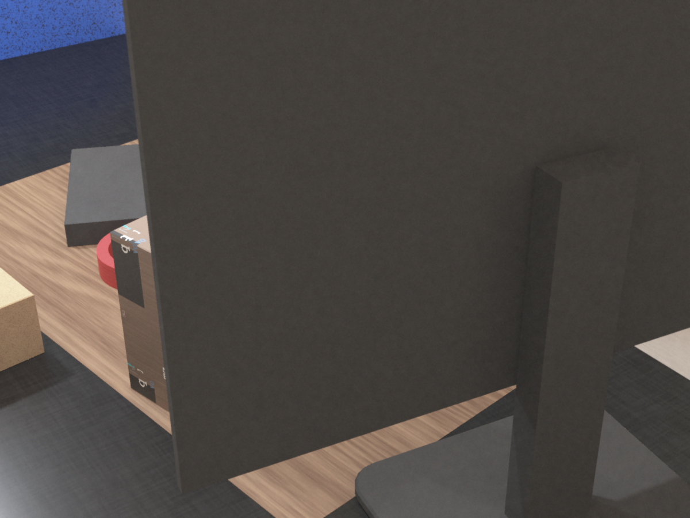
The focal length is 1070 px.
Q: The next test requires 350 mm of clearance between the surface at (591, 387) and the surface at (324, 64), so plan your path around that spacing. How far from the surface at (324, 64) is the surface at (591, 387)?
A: about 297 mm
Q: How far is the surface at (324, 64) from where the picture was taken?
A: about 526 mm
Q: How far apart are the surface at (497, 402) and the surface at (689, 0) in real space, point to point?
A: about 382 mm
